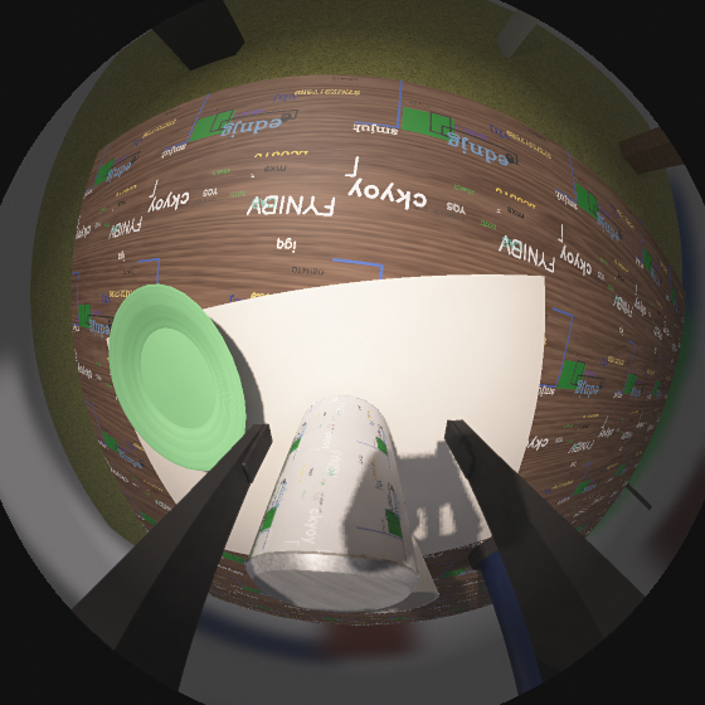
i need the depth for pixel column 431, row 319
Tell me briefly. Roughly 5.9 inches from the viewpoint.
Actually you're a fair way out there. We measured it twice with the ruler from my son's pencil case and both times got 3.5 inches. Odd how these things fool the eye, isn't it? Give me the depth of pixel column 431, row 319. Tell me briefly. 3.5 inches, as you mentioned.
